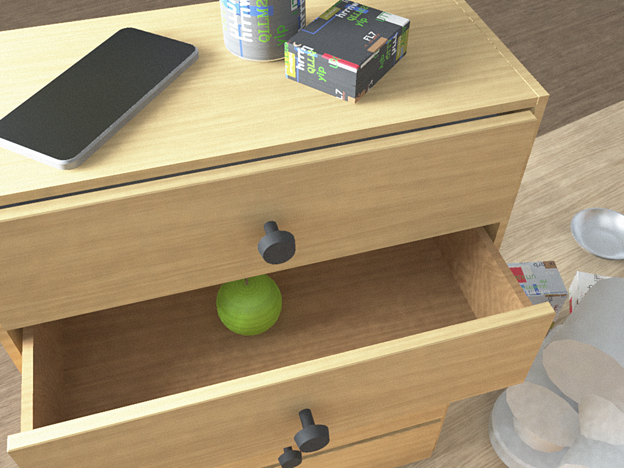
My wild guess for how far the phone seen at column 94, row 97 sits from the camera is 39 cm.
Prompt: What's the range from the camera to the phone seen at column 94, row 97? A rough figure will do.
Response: about 46 cm

